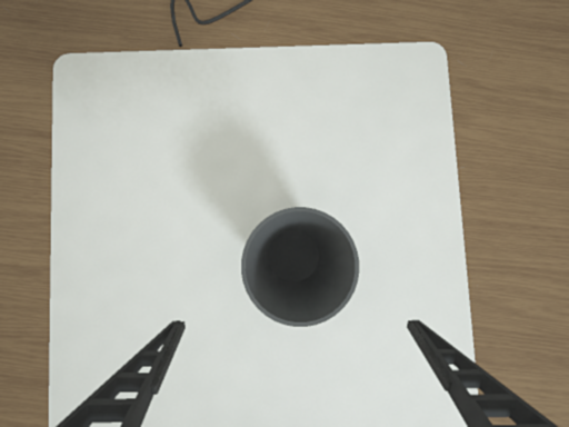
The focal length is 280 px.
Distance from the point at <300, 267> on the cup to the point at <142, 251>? 16 centimetres
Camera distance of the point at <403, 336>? 28.3 centimetres
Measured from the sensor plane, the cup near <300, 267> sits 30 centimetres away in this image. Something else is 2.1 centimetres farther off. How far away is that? 32.1 centimetres
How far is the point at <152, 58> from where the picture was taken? 31.8 centimetres
